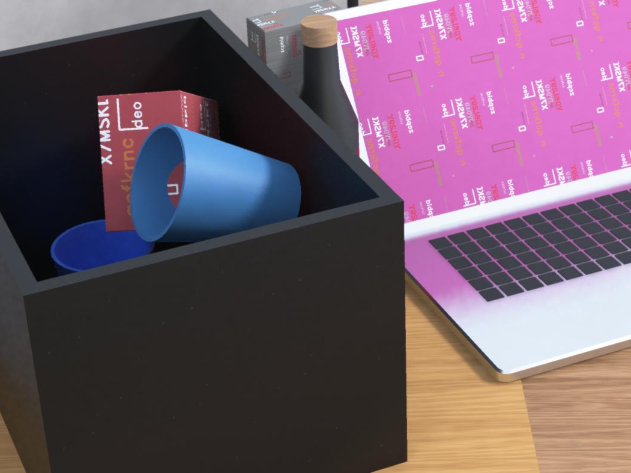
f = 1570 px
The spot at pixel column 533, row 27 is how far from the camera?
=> Approx. 146.9 cm
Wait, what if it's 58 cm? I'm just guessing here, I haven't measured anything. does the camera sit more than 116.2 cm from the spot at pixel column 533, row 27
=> Yes
